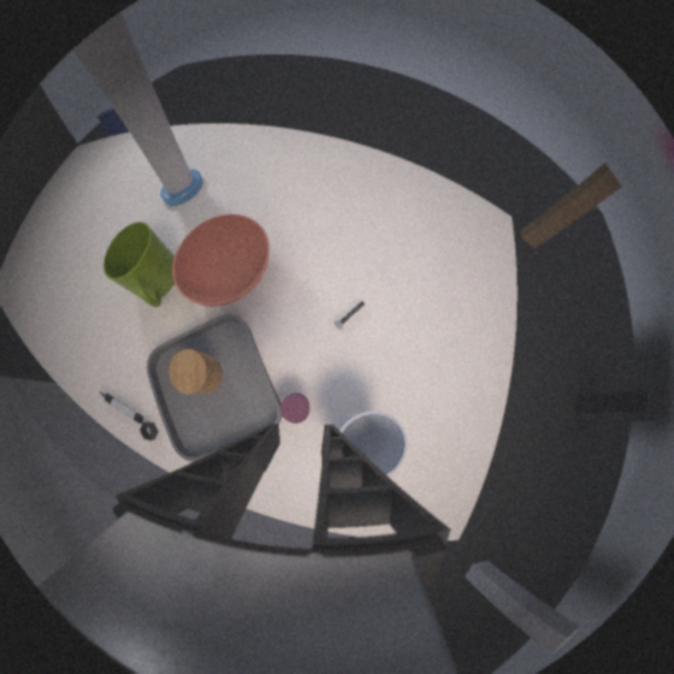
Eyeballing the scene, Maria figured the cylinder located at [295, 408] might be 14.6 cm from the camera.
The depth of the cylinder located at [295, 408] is 26.3 cm.
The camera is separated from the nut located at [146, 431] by 26.3 cm.
